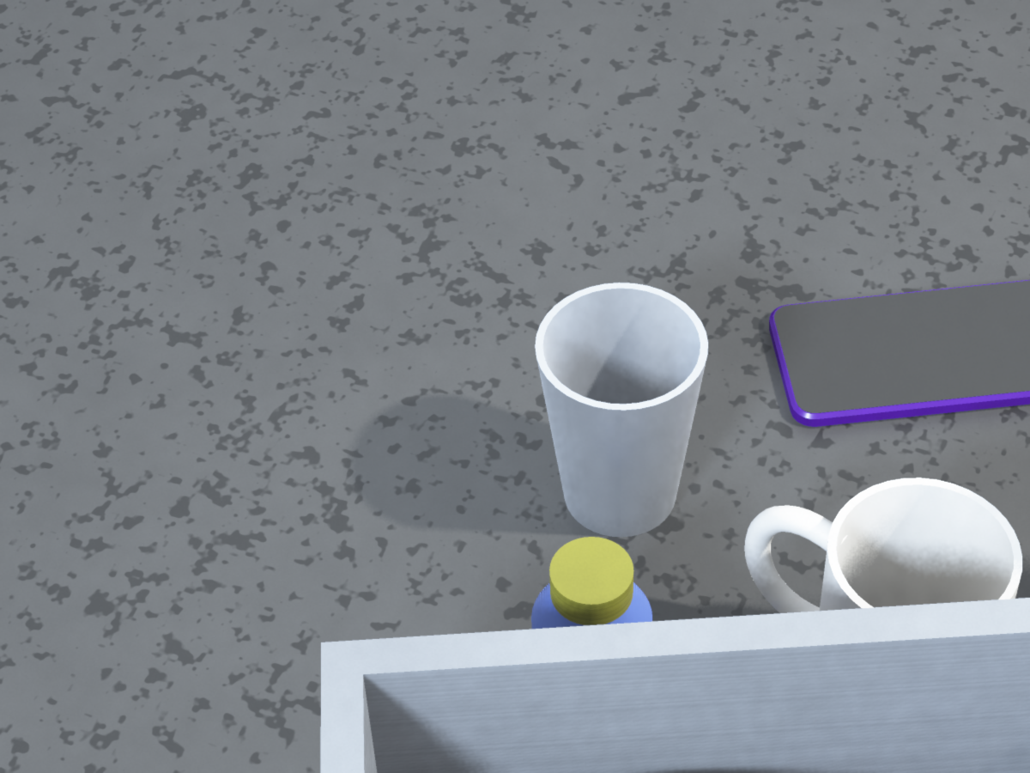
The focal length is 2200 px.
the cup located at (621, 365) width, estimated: 2.4in
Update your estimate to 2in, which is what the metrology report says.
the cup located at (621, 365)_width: 2in
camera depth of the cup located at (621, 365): 29.8in
